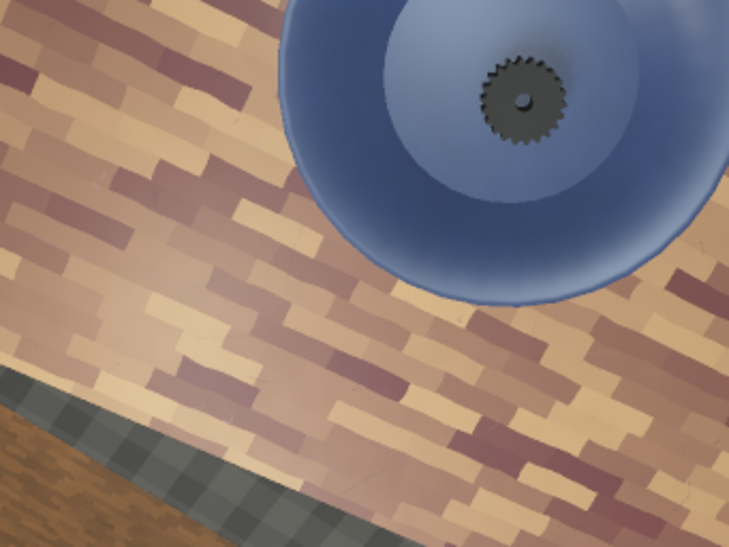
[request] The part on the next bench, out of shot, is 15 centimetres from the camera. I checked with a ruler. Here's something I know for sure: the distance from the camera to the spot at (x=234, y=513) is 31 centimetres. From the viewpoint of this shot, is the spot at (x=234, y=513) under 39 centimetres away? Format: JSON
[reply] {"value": true}
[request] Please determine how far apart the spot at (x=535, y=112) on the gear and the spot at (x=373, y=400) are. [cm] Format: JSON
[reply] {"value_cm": 9.6}
